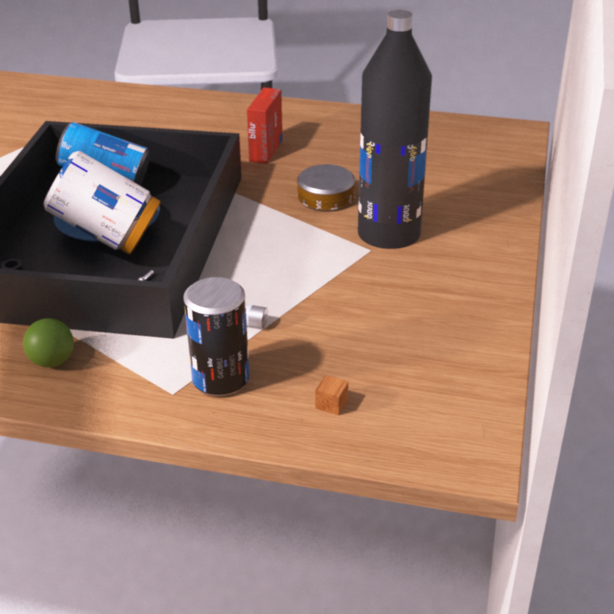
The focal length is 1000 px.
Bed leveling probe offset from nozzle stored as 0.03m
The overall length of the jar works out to 0.13m.
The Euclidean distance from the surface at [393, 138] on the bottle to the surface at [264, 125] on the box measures 0.32m.
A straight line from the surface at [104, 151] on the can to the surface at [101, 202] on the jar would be 0.2m long.
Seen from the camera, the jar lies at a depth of 1.25m.
